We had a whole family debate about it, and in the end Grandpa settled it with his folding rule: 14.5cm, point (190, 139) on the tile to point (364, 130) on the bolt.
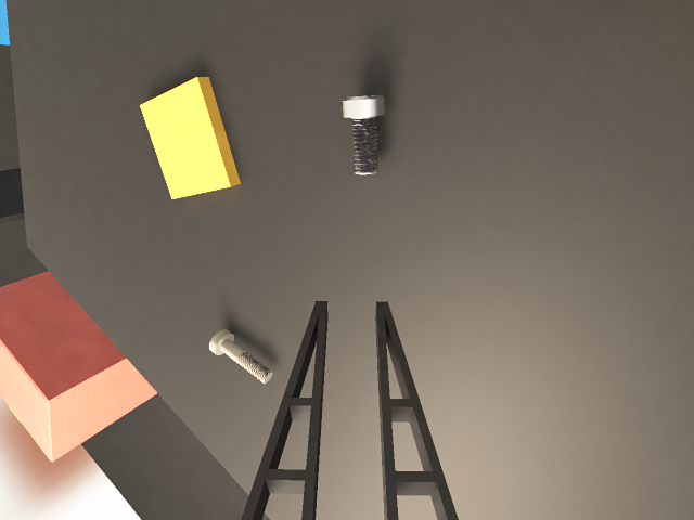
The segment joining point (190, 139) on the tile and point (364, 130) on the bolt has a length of 14.5cm.
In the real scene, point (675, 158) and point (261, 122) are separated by 21.2cm, point to point.
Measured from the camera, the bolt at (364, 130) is 21cm away.
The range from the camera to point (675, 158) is 15.8cm.
